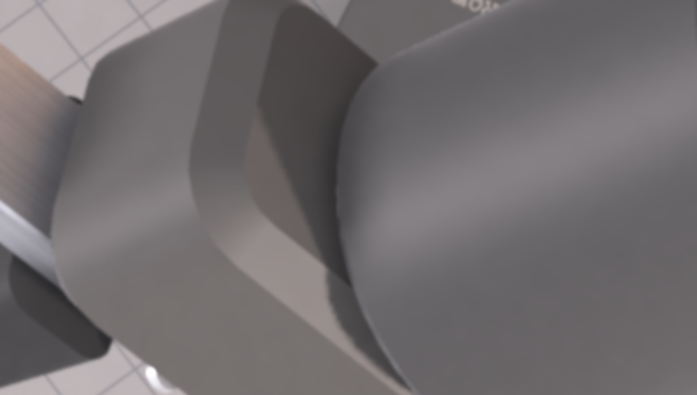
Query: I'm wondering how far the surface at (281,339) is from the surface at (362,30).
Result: Around 0.489 m.
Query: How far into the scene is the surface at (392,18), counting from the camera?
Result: Around 1.066 m.
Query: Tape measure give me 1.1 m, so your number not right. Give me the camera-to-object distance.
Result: 1.1 m.
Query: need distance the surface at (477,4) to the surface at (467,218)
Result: Around 0.523 m.
